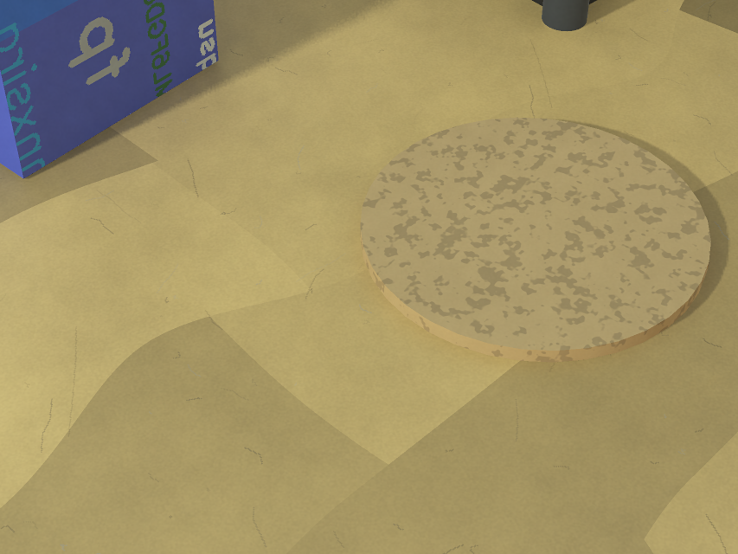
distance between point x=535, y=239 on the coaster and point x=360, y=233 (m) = 0.04
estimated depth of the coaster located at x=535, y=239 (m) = 0.37
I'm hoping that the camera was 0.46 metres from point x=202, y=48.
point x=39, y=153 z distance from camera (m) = 0.39
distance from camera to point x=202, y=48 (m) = 0.42
